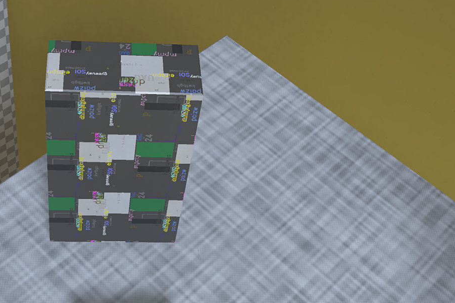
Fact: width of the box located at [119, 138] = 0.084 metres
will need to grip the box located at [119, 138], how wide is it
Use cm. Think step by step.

Physical size ≈ 8.4 cm, as given
Answer: 8.4 cm
